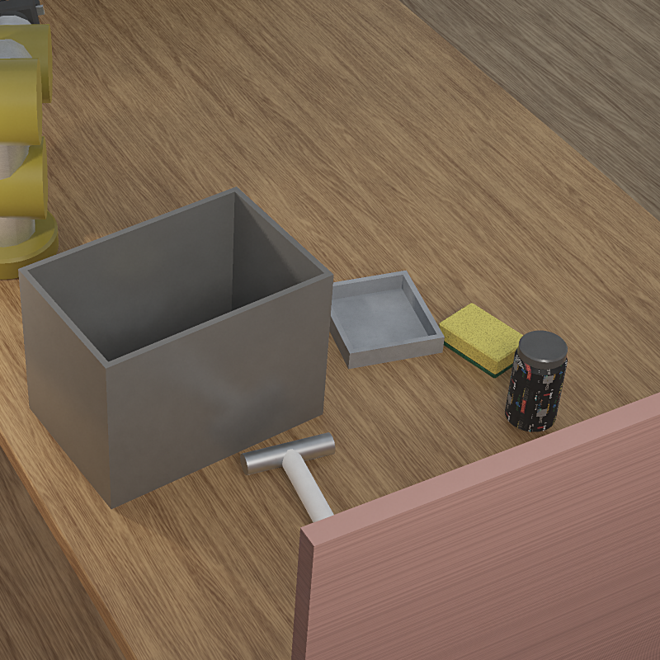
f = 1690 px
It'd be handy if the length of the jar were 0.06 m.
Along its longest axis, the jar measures 0.13 m.
